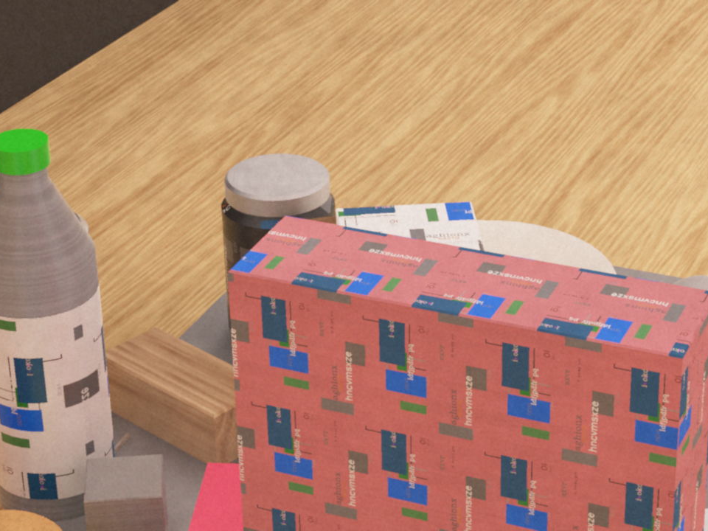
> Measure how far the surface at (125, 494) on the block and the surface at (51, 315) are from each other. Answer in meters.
0.103 metres
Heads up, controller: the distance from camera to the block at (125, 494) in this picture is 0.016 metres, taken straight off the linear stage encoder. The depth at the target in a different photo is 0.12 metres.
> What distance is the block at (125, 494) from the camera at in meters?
I think there's been a mix-up: it looks like 1.091 metres, not 0.016 metres.
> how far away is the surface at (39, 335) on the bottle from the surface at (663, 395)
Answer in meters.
0.434 metres
